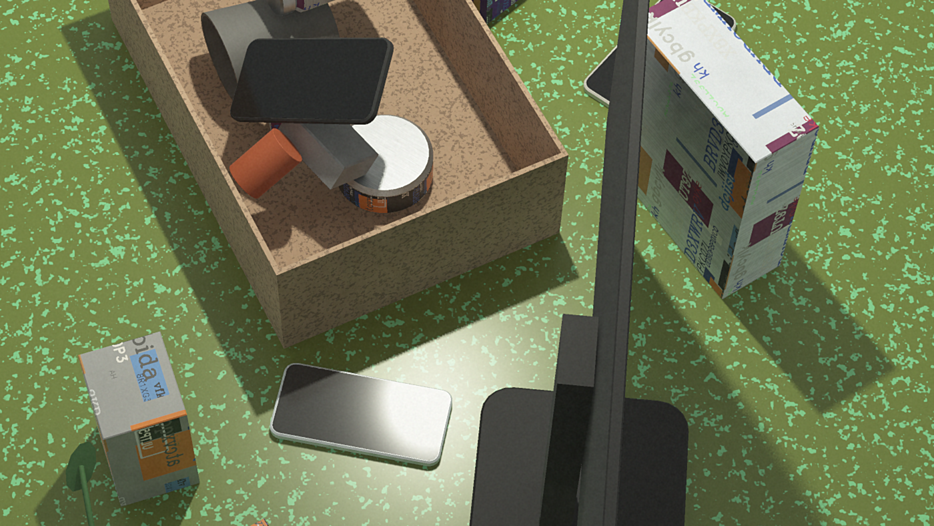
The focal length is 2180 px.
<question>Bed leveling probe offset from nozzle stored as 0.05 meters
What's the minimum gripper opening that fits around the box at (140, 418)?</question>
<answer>About 0.07 meters</answer>
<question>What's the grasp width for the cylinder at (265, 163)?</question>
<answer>About 0.04 meters</answer>
